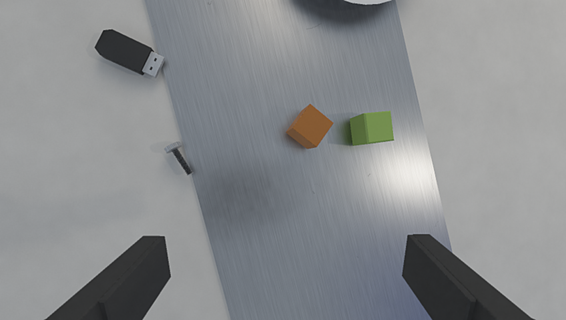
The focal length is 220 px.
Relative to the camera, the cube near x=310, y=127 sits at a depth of 20 centimetres.
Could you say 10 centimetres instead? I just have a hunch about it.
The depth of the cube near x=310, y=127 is 20 centimetres.
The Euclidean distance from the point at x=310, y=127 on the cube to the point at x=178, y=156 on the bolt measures 12 centimetres.
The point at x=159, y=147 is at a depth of 21 centimetres.
